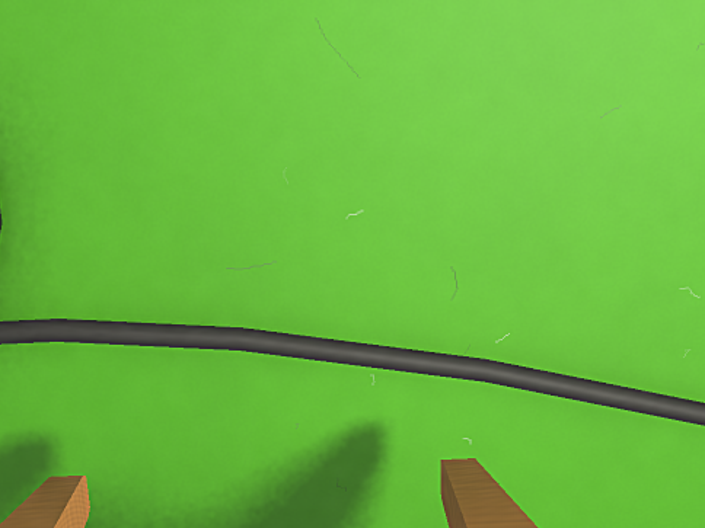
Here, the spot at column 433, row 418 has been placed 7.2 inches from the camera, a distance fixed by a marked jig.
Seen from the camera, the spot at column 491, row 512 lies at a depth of 5.1 inches.
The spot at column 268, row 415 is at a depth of 7.1 inches.
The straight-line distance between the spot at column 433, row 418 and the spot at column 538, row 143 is 2.7 inches.
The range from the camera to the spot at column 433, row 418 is 7.2 inches.
